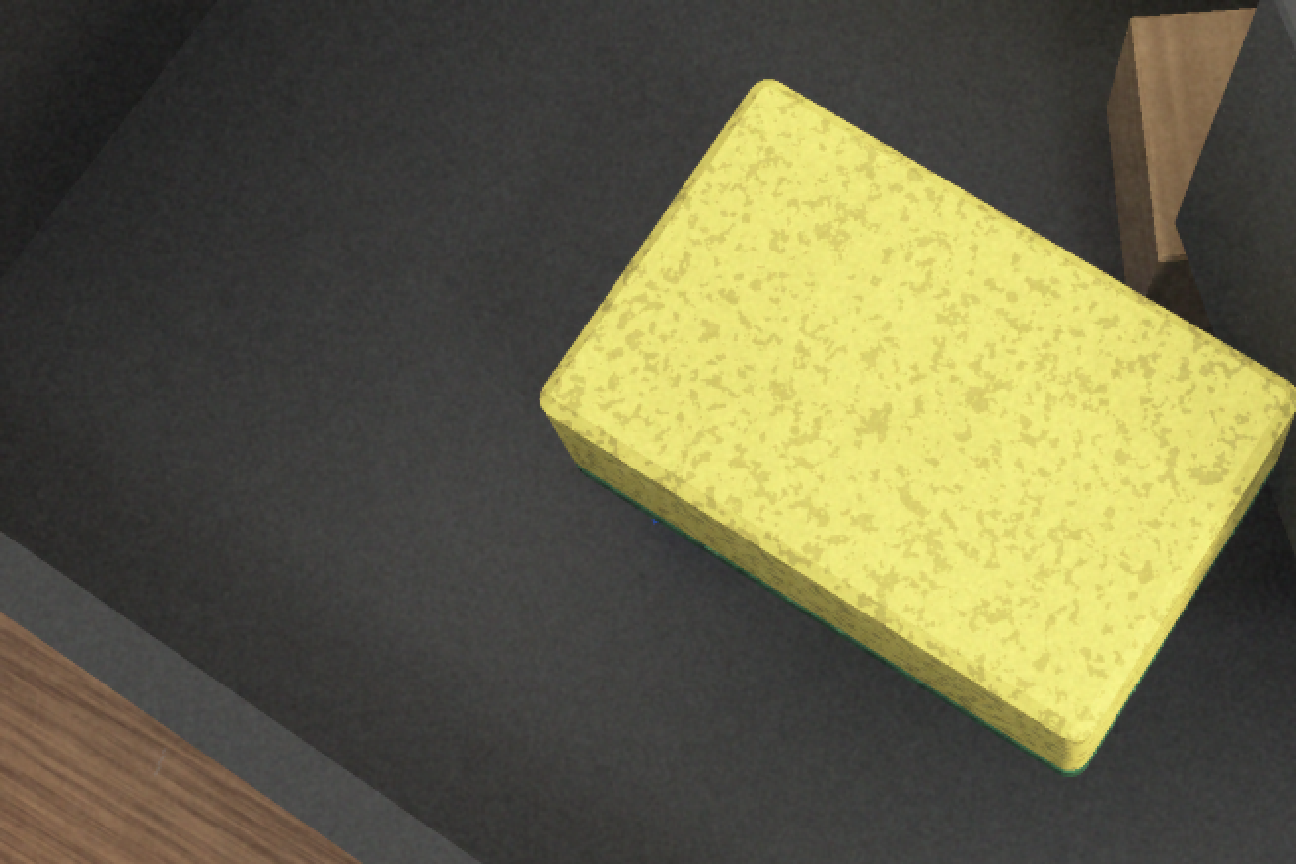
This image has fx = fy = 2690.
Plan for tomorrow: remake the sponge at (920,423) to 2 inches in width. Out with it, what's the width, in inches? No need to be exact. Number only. 3
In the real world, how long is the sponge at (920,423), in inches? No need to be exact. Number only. 4
